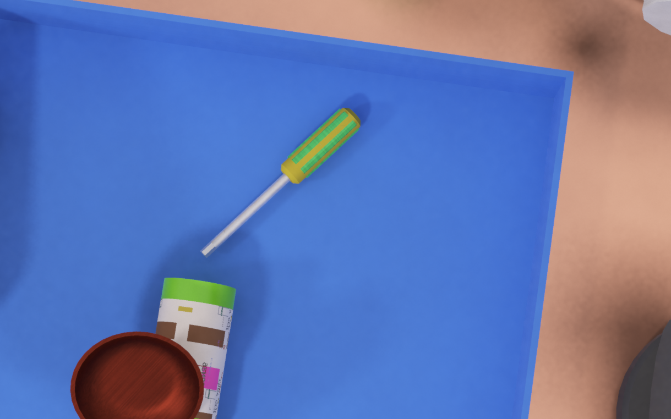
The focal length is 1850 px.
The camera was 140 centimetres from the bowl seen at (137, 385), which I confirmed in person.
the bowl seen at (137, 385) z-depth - 140 centimetres
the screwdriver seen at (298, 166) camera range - 147 centimetres
